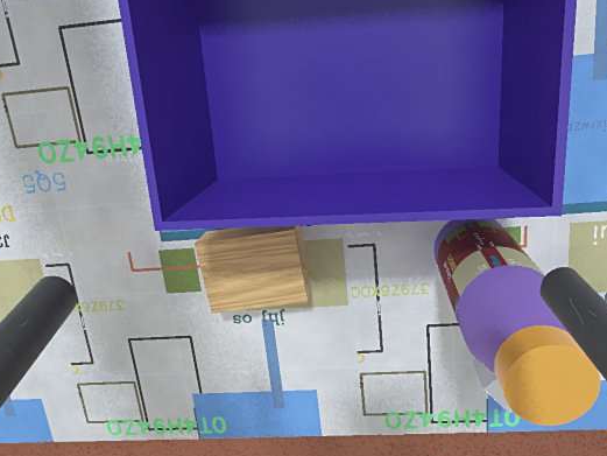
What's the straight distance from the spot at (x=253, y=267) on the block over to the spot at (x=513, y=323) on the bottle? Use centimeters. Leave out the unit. 14.6
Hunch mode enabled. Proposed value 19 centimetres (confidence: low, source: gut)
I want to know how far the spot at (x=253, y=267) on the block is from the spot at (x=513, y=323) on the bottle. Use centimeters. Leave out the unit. 14.6
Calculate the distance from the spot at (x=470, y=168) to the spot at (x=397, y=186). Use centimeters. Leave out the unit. 5.3
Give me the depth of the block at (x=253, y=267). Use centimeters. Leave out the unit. 28.6
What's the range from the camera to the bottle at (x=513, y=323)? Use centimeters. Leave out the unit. 18.1
